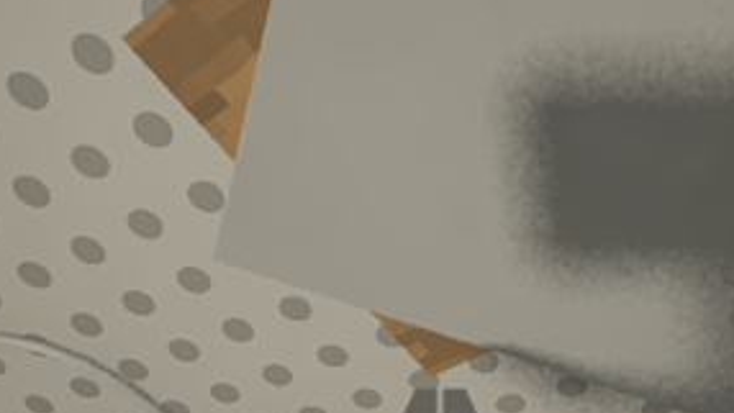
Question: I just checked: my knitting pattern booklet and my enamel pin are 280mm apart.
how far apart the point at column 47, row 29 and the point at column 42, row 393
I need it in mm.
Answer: 212

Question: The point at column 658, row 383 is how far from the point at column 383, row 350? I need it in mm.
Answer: 160

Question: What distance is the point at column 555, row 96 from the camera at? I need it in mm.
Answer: 114

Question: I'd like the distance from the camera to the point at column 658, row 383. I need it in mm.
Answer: 150

